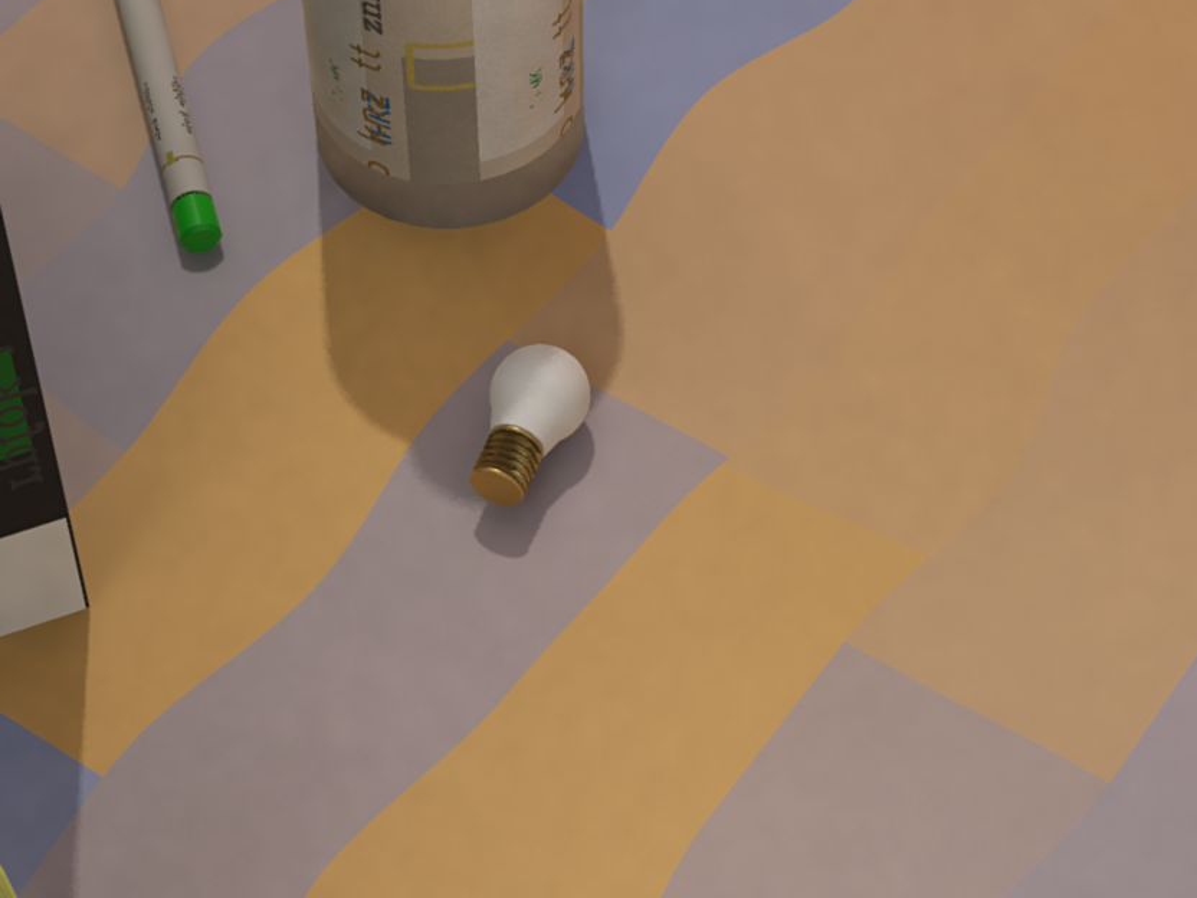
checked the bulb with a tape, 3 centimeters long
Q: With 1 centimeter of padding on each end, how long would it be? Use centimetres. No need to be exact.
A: 5 centimeters
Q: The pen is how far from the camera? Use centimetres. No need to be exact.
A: 67 centimeters
